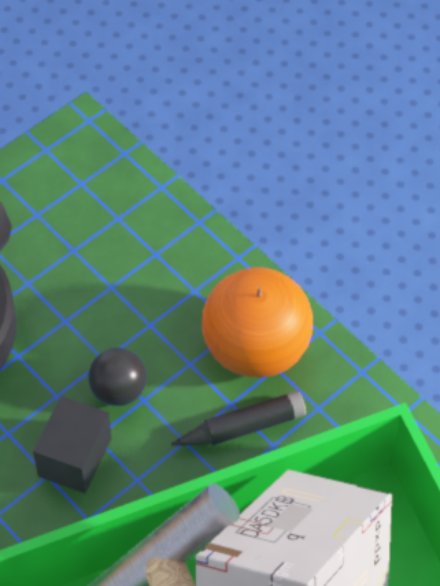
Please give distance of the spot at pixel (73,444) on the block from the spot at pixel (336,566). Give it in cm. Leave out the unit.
22.2
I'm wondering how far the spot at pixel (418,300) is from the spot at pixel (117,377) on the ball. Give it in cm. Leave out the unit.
116
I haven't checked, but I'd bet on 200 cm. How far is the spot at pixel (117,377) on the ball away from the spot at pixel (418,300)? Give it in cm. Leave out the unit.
116
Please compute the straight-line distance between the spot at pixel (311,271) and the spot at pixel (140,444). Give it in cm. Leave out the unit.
113.7
